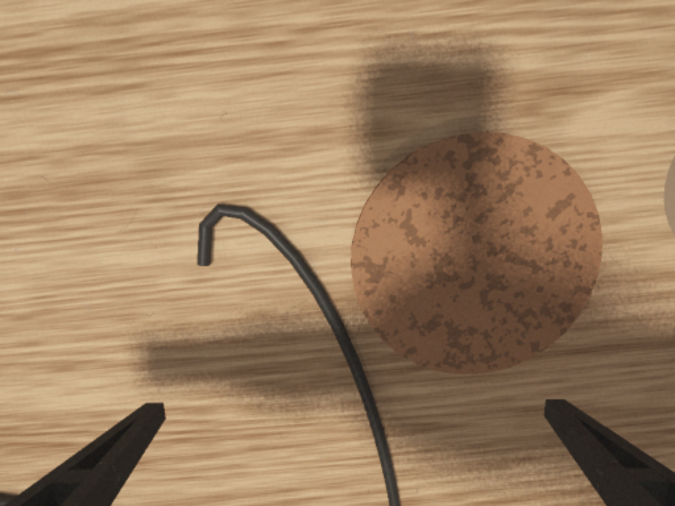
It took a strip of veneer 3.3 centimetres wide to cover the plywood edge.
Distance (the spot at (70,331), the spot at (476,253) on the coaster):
15 centimetres
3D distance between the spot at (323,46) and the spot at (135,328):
12 centimetres
